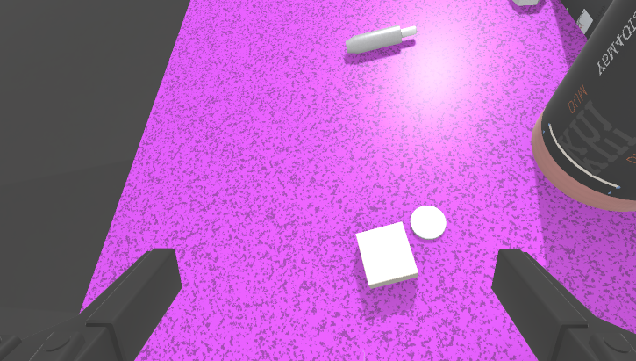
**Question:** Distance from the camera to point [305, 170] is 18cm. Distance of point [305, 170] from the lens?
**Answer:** 18cm

